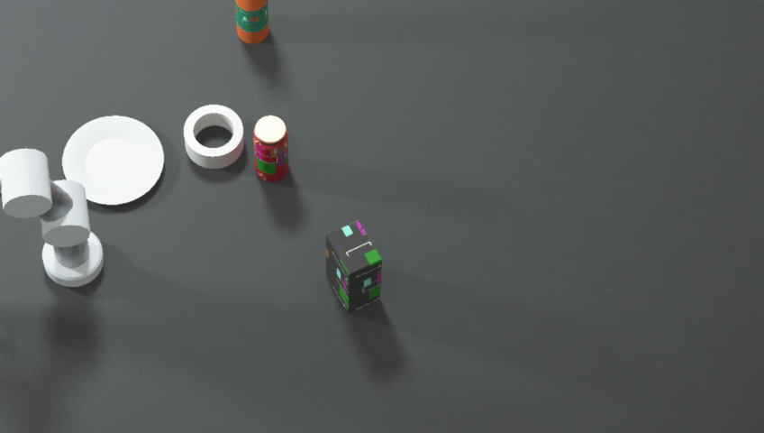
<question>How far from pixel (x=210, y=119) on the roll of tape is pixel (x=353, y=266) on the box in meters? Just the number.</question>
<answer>0.48</answer>
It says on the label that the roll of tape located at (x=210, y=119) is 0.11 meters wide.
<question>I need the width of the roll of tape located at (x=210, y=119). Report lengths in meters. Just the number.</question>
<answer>0.11</answer>
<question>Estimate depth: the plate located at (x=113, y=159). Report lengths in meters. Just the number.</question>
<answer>4.64</answer>
